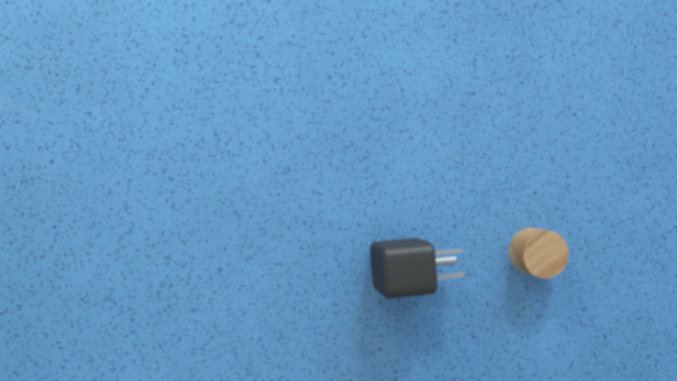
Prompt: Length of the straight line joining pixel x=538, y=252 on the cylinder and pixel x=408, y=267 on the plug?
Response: 7.9 cm.

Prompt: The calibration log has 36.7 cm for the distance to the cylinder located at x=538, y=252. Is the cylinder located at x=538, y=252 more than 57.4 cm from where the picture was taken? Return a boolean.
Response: False

